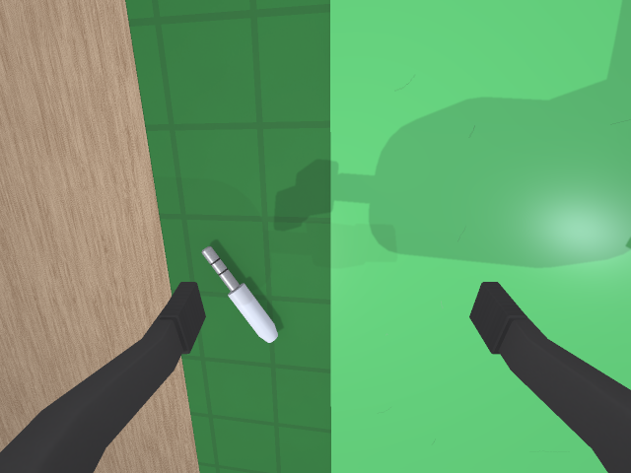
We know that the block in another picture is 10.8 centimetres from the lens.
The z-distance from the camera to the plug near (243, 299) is 17.1 centimetres.
